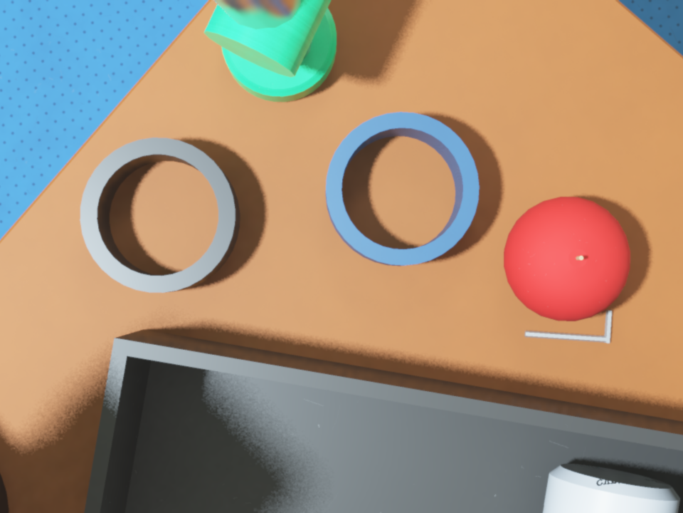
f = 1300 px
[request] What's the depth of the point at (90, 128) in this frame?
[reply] approx. 164.7 cm
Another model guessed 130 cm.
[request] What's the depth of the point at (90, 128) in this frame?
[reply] approx. 164.7 cm
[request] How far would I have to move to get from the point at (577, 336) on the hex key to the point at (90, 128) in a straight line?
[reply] approx. 95 cm
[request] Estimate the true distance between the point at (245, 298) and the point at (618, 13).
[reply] approx. 31.1 cm
